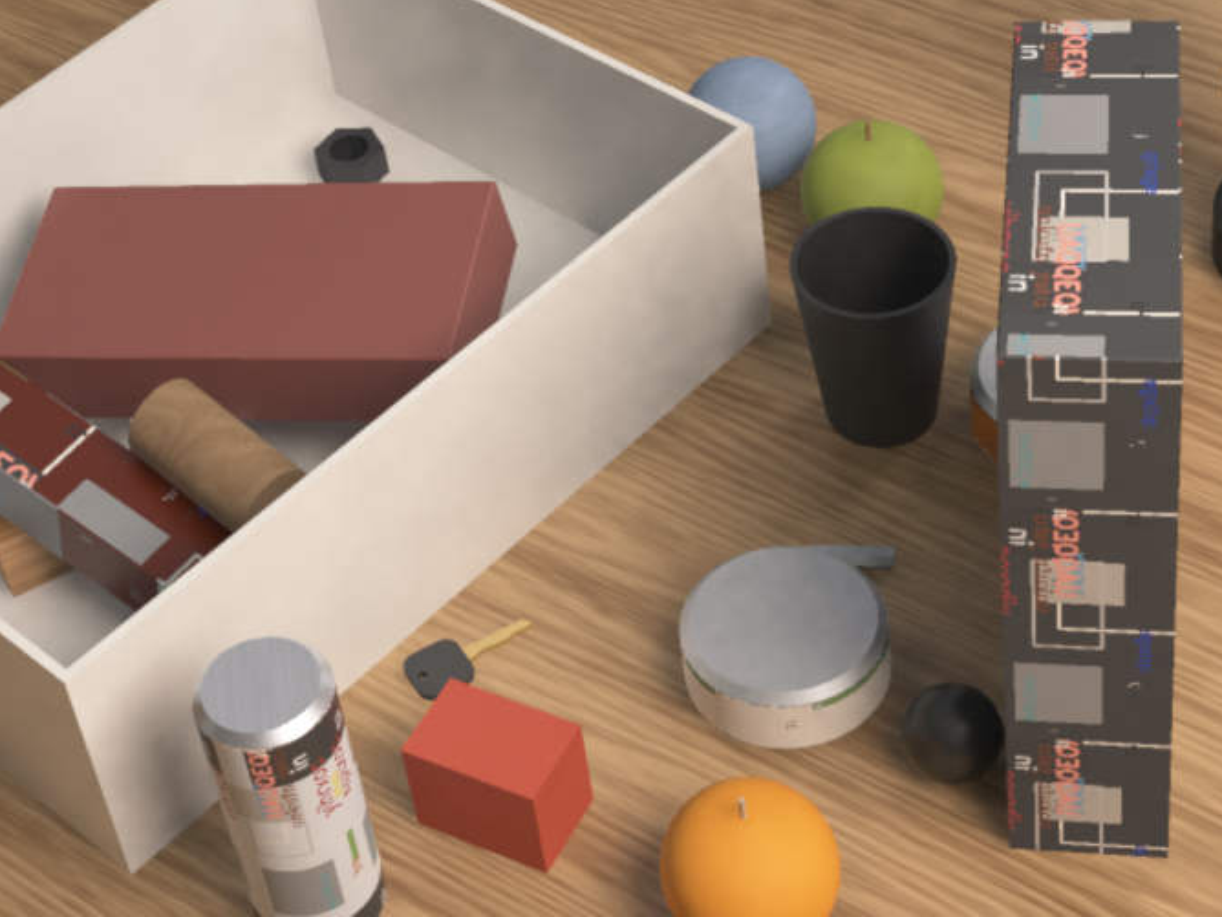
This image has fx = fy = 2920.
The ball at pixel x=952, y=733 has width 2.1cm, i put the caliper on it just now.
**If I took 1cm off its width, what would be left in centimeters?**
1.1cm

